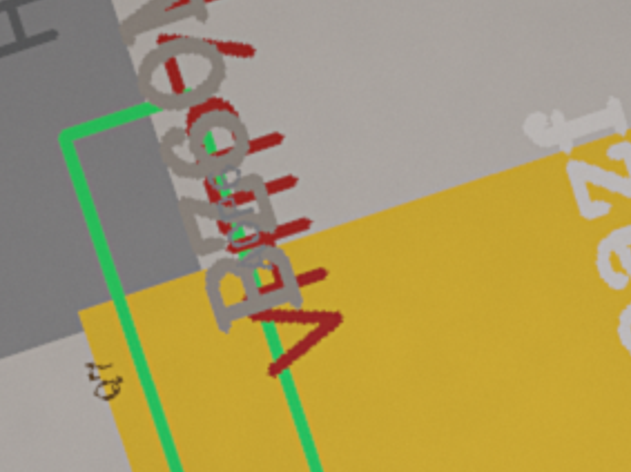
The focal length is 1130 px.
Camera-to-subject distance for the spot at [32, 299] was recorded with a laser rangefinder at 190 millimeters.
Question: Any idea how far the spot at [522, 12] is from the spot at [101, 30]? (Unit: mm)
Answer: Straight line: 71 millimeters.

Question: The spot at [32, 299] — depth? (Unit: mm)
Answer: The depth is 190 millimeters.

